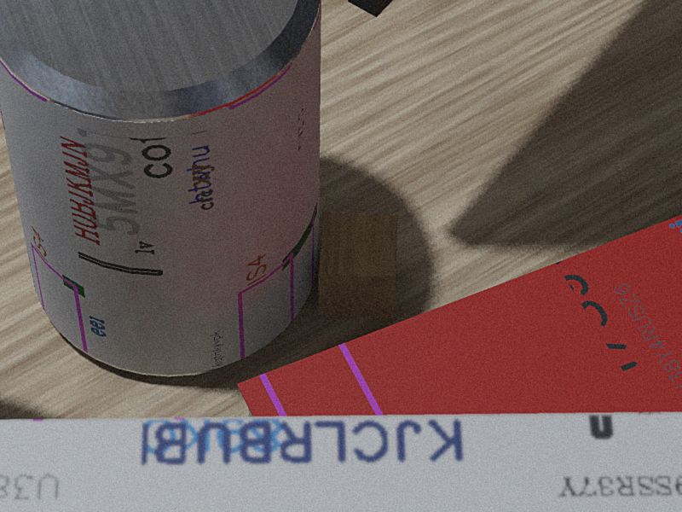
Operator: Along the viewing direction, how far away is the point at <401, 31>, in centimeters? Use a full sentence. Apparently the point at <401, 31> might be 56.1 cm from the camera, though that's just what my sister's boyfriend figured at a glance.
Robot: The camera is separated from the point at <401, 31> by 58.2 centimeters.
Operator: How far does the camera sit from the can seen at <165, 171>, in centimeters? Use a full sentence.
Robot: The distance from the camera to the can seen at <165, 171> is 44.2 centimeters.
